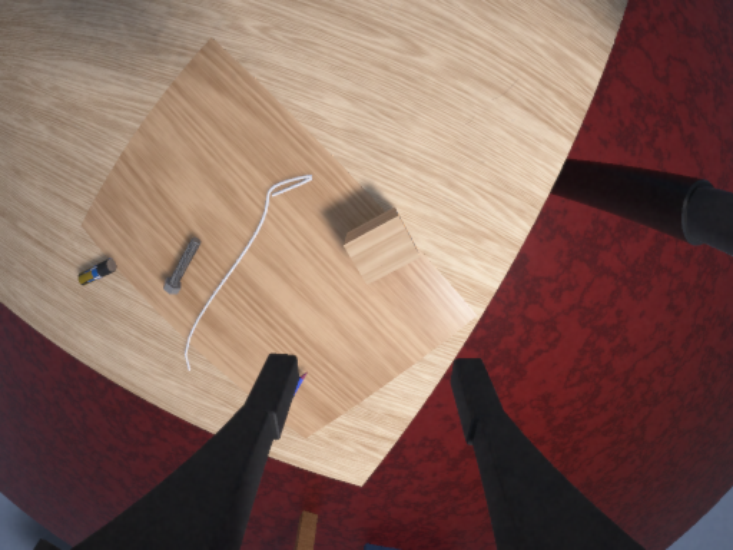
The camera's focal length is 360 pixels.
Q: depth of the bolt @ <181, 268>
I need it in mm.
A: About 360 mm
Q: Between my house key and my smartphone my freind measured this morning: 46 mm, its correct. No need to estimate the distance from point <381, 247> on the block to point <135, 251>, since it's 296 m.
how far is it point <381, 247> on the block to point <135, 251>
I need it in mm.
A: About 296 mm, going by the photo. Is 296 m a typo?
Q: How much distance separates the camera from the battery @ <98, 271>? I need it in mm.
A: About 359 mm
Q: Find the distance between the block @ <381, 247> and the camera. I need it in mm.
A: About 313 mm
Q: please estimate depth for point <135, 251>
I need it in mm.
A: About 369 mm
